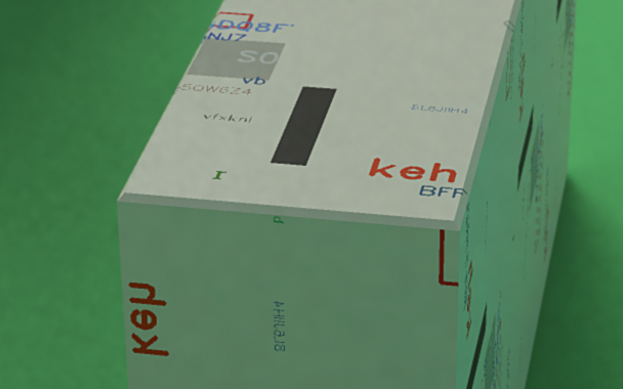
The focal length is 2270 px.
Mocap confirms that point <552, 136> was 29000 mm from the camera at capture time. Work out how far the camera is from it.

Roughly 393 mm. The 29000 mm figure must have the wrong number or unit.

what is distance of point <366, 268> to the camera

It's roughly 260 mm from the lens.

